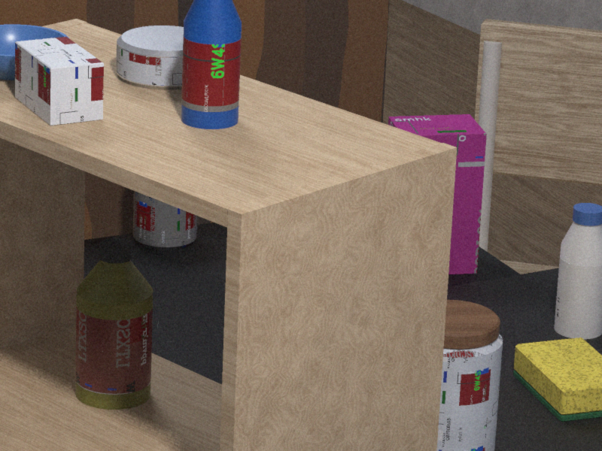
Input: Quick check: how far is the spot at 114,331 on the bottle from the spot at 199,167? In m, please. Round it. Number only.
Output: 0.3
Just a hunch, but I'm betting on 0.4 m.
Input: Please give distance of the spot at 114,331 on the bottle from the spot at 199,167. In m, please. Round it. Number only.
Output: 0.3
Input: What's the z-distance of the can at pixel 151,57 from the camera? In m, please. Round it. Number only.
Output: 2.2
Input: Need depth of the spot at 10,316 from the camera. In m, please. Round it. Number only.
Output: 2.4
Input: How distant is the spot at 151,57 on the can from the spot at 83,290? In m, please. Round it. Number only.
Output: 0.2
